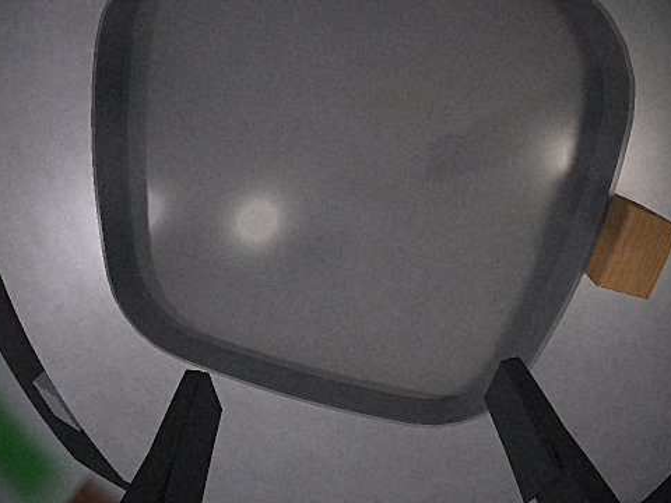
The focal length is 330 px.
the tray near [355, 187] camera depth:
174 mm
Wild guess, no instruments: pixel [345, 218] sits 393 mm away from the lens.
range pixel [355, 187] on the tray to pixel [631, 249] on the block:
147 mm
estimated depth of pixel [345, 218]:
182 mm
